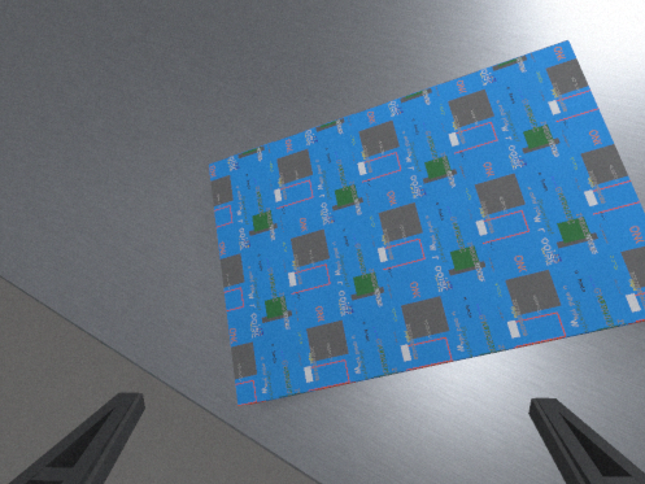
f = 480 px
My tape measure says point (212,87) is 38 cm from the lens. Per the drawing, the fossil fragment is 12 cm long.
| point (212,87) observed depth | 38 cm. |
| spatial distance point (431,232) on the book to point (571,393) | 11.1 cm. |
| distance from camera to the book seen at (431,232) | 28.1 cm. |
